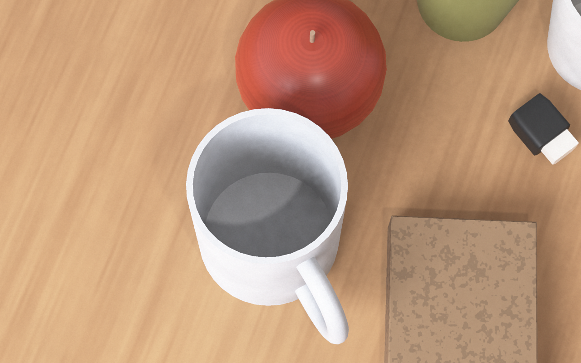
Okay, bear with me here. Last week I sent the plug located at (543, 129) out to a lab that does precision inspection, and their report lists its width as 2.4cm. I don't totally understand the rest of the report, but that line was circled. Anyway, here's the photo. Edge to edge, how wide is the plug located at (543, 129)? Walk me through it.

Physical size = 2.4 cm, as given
So the width is 2.4 cm.
